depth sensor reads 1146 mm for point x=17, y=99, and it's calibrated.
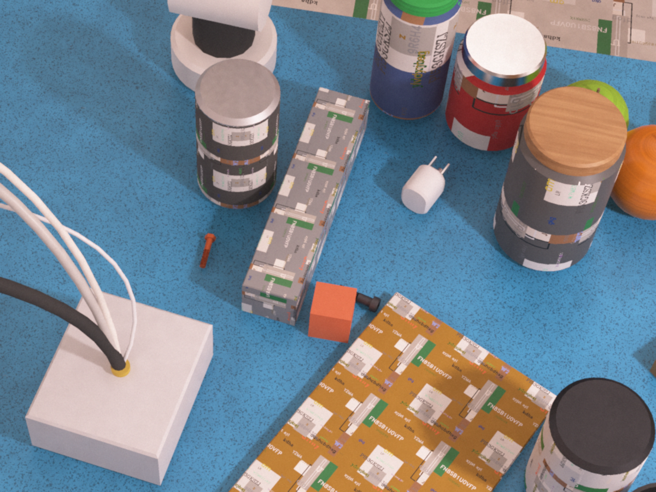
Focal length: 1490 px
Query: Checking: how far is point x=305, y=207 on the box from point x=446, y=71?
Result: Straight line: 162 mm.
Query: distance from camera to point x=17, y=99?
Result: The camera is 1146 mm from point x=17, y=99.
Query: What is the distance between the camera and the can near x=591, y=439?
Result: The depth is 910 mm.
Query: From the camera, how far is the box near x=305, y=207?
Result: The depth is 1064 mm.
